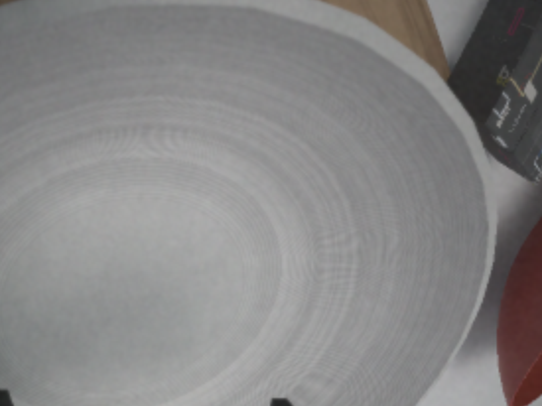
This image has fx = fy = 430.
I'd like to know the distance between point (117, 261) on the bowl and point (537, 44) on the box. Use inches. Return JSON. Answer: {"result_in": 5.5}
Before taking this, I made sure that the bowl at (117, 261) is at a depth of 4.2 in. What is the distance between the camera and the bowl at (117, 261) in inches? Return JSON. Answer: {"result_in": 4.2}
